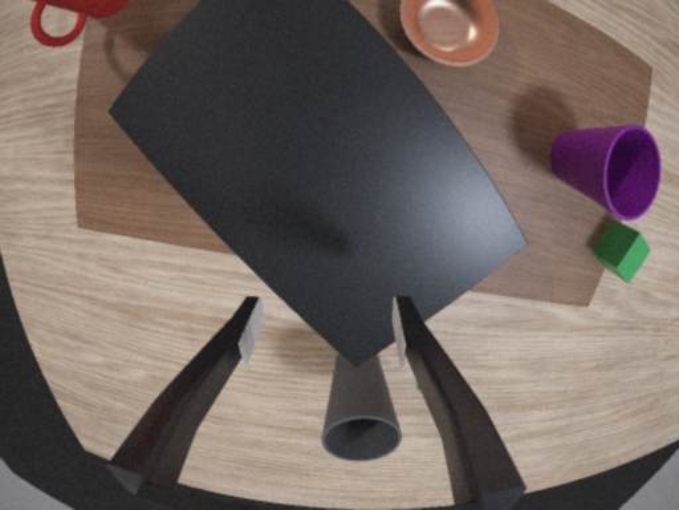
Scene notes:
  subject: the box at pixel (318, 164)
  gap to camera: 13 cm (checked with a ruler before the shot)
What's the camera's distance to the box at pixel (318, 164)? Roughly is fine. 13 cm
